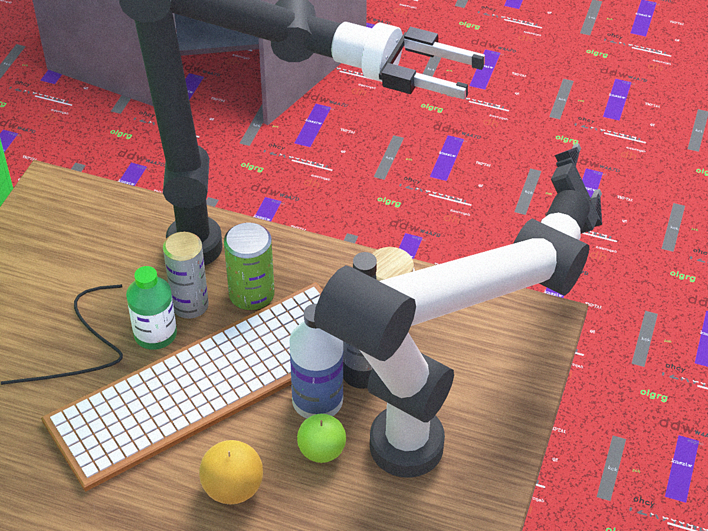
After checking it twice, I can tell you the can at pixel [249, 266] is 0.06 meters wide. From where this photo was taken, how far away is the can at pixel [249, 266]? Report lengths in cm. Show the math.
Actual size ≈ 6.0 cm, as given
Endpoints: (226, 268), (272, 264)
Apparent size = √((272 − 226)² + (268 − 264)²) = 46 px
Focal length ≈ 1350 px
Depth = focal length × actual size / apparent size = 1350 × 6.0 / 46 = 176.1 cm
